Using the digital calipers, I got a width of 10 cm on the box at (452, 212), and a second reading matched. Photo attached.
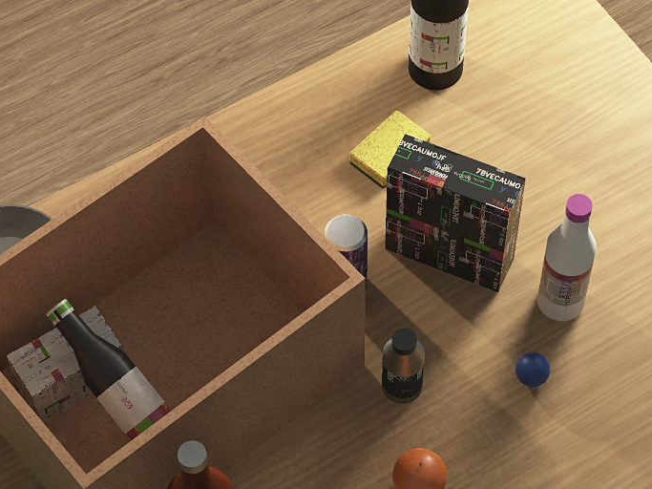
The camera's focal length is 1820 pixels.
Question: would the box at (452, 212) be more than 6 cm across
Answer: yes

